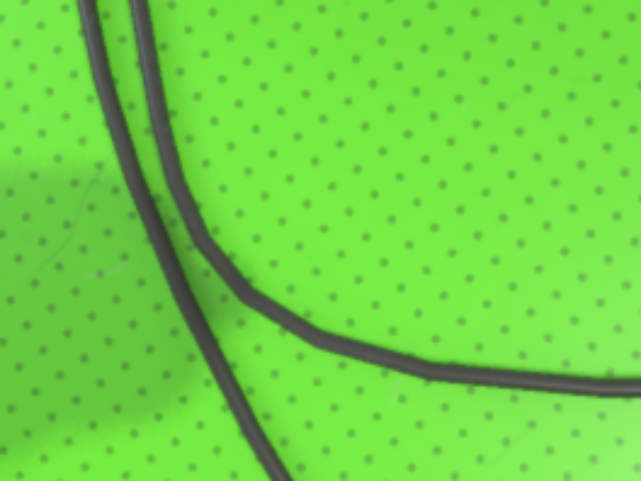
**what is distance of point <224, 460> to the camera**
27.7 cm

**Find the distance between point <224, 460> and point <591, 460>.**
9.9 cm

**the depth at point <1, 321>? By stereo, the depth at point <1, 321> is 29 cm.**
29 cm

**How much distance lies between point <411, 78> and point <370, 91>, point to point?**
1.2 cm

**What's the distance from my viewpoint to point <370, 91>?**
28.1 cm

